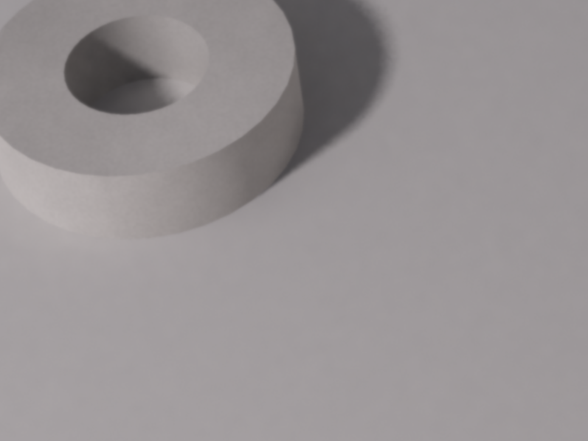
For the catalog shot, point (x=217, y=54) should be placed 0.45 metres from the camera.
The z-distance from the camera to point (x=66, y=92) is 0.58 metres.
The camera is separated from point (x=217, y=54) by 0.59 metres.
